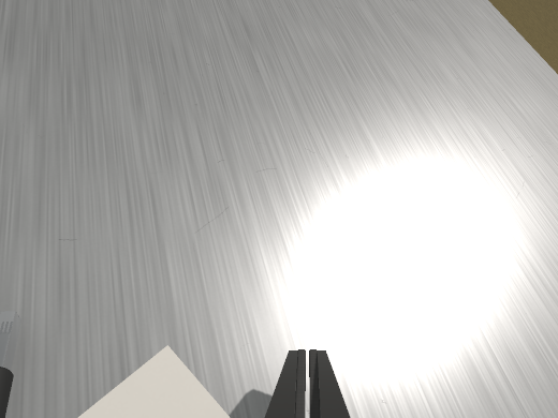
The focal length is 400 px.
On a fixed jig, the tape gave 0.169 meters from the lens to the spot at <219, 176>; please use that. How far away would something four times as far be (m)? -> 0.676
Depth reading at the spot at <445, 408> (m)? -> 0.134
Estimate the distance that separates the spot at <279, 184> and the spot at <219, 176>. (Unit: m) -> 0.026
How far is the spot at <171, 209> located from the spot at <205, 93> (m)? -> 0.07
